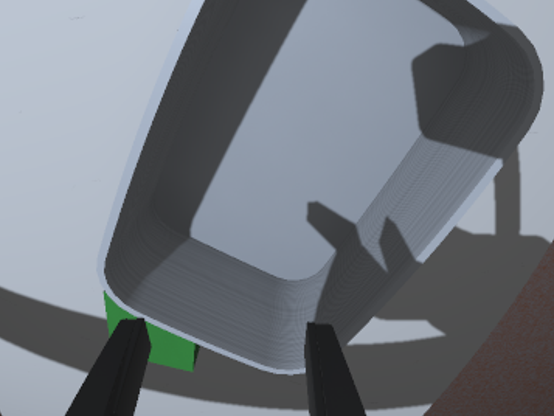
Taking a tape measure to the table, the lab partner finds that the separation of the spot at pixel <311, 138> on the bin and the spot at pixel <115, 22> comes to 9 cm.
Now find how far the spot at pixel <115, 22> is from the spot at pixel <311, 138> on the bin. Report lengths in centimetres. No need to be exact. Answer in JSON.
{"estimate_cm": 9}
